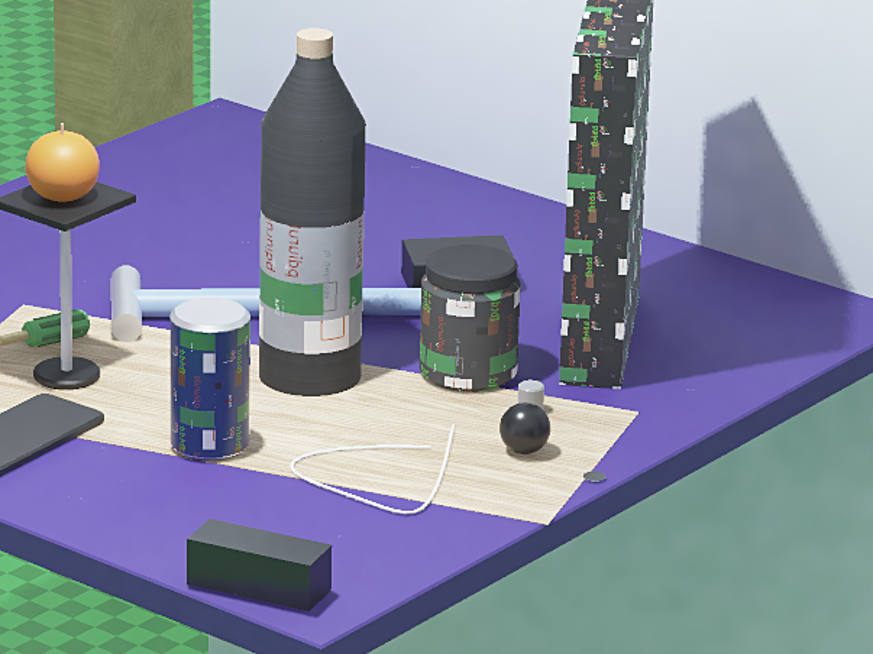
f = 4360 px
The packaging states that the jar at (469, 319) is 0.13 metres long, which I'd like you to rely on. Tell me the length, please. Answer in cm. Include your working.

Physical size = 13.0 cm (from the question)
So the length is 13.0 cm.
